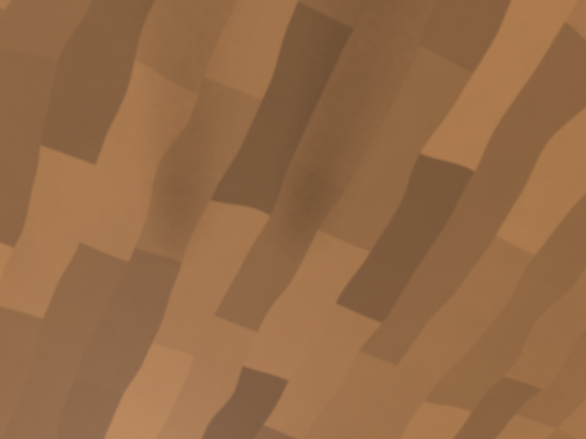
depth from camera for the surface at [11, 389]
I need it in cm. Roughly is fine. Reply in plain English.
19 centimetres or so.
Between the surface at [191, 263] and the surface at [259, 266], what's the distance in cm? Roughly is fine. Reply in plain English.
That's roughly 2 centimetres.
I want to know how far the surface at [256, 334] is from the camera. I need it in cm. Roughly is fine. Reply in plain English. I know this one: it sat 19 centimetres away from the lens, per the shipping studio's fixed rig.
Depth: 19 centimetres.
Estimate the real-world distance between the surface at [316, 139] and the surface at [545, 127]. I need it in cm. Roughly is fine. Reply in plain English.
Straight line: 6 centimetres.
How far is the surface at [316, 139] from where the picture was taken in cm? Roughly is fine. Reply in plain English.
The depth is 17 centimetres.
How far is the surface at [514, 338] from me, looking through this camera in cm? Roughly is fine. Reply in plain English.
The depth is 20 centimetres.
